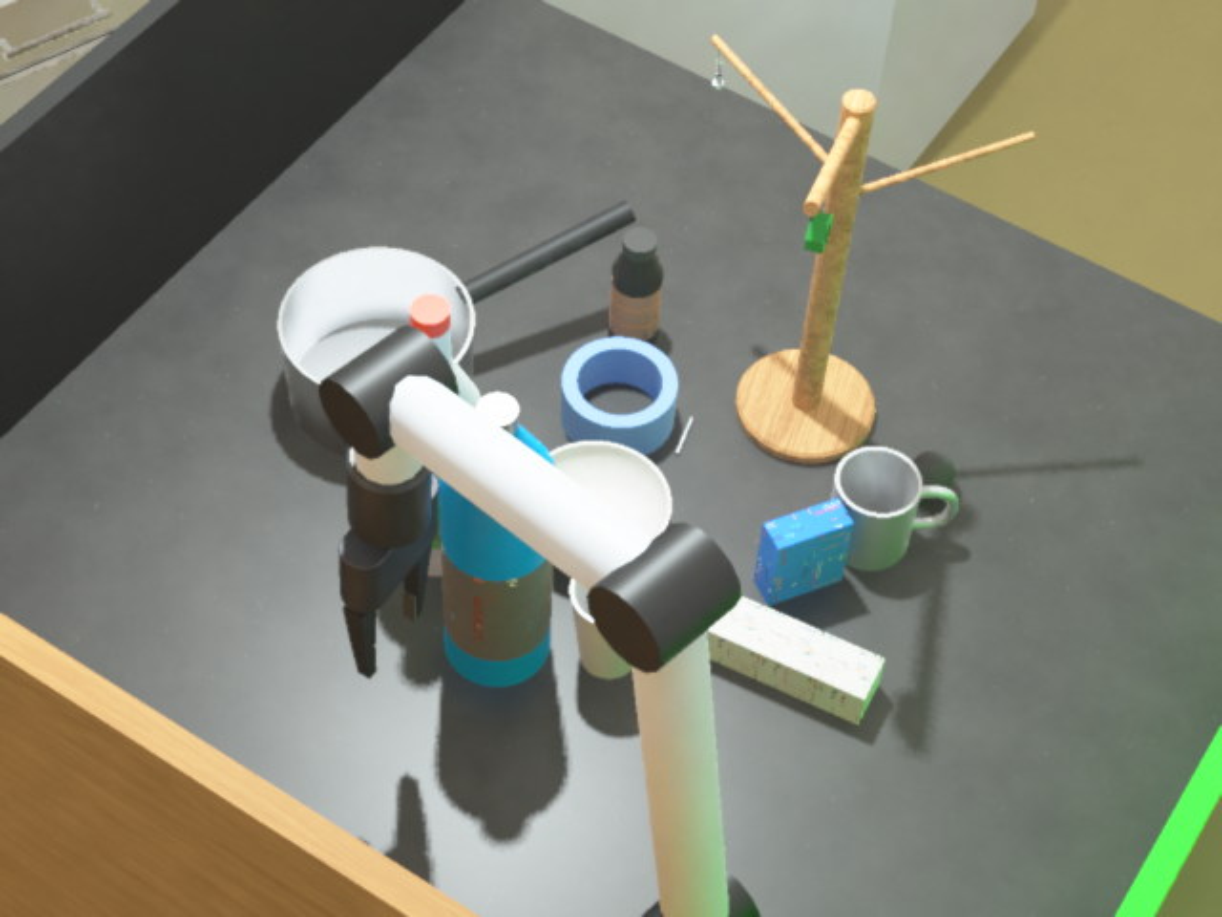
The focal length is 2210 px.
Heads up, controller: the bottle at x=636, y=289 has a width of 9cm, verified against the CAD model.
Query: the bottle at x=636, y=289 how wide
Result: 9cm wide.
